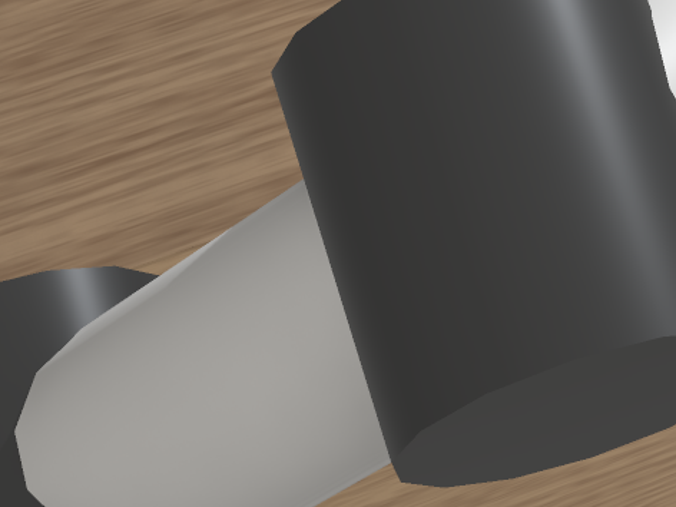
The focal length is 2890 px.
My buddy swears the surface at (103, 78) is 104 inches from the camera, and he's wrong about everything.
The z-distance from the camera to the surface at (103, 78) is 76.8 inches.
